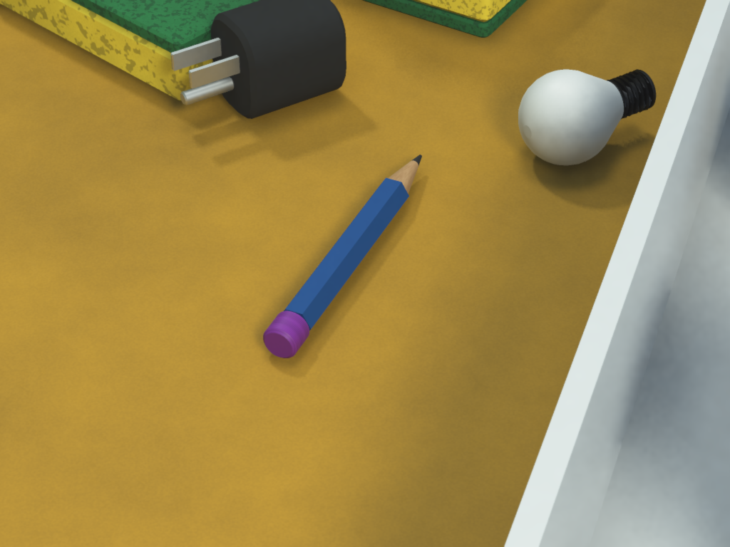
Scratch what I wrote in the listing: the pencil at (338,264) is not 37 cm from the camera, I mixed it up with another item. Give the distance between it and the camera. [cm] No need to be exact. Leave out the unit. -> 53
